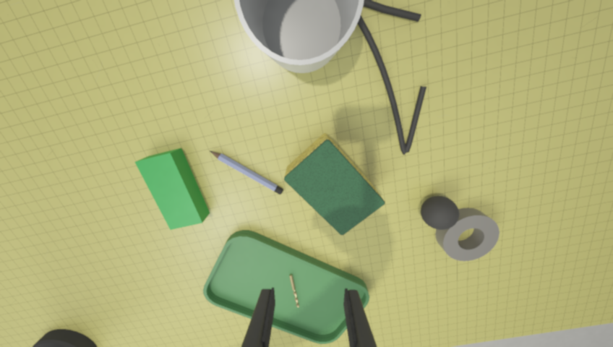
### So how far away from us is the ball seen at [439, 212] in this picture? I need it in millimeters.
256mm

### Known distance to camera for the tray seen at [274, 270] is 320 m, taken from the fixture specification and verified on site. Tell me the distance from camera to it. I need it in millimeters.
Roughly 325mm. The 320 m figure must have the wrong number or unit.

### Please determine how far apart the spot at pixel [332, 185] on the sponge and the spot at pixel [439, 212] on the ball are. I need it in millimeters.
125mm

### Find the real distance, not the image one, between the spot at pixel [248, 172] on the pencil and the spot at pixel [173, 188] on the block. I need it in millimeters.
83mm

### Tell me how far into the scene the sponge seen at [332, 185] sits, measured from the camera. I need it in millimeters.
240mm

